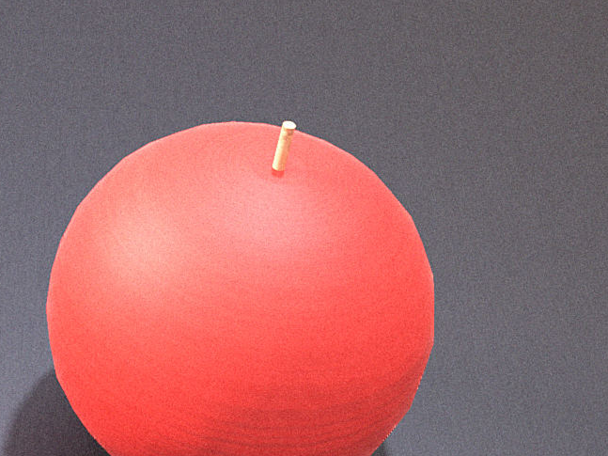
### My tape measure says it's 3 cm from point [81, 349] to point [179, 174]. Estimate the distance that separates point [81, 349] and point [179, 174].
I get 3 cm.

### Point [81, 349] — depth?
23 cm.

